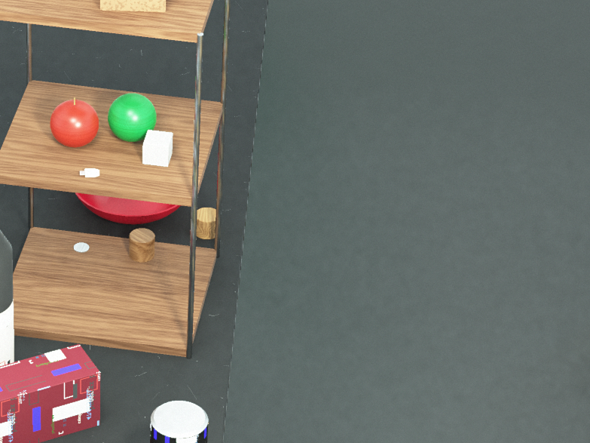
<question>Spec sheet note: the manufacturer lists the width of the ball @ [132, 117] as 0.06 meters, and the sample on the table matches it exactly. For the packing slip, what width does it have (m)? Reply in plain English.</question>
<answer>0.06 meters</answer>
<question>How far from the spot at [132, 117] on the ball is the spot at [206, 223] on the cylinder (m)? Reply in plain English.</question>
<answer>I get 0.32 meters.</answer>
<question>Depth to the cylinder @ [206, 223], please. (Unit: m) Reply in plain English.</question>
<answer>Depth: 3.46 meters.</answer>
